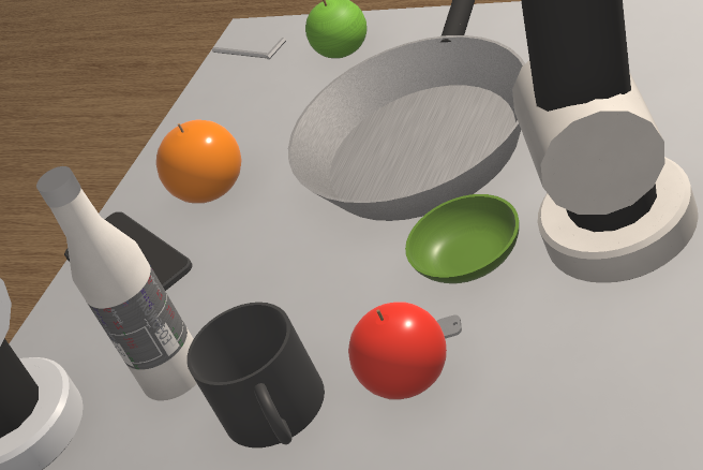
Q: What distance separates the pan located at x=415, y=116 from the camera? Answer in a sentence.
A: Its depth is about 5.1 feet.
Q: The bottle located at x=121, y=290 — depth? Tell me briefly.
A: 4.3 feet.
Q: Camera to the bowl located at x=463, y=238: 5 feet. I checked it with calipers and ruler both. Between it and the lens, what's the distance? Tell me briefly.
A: Depth: 5 feet.
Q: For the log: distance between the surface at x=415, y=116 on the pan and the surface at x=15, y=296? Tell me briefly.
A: 5 feet
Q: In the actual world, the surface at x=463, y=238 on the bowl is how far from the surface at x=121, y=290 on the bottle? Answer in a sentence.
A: It comes to 1.1 feet.
